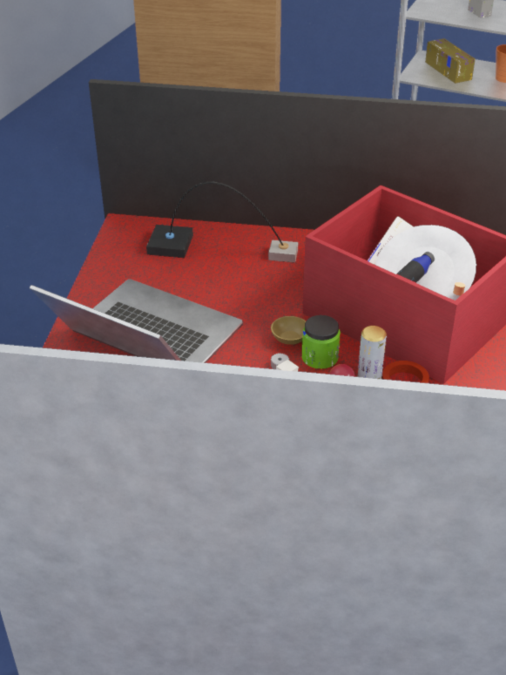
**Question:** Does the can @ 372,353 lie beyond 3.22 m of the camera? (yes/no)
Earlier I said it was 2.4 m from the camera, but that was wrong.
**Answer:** No

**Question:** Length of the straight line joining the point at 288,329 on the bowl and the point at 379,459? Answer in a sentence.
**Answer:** The point at 288,329 on the bowl and the point at 379,459 are 0.66 m apart.

